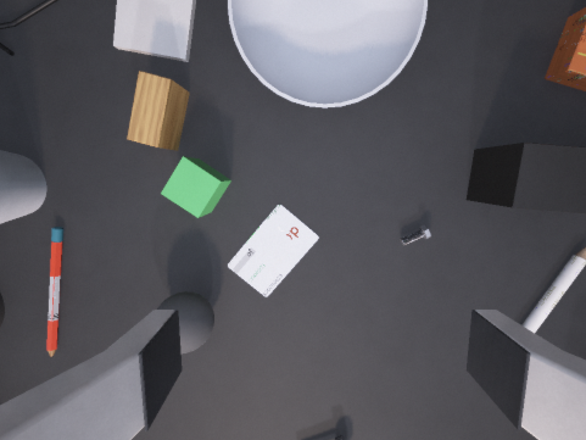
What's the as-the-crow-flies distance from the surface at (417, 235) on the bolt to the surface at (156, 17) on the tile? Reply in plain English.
318 millimetres
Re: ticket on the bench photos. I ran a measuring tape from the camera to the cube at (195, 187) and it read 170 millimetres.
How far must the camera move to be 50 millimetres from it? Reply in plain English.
That would be 120 millimetres.
